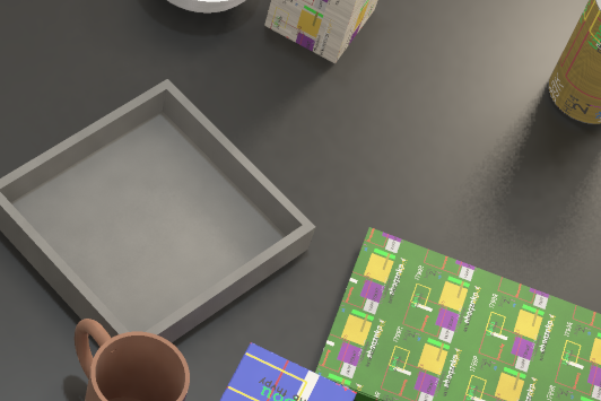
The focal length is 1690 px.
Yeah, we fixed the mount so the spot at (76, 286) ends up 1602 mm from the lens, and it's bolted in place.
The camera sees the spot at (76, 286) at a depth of 1602 mm.
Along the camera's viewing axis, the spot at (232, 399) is 1431 mm out.
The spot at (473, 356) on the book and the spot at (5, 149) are 519 mm apart.
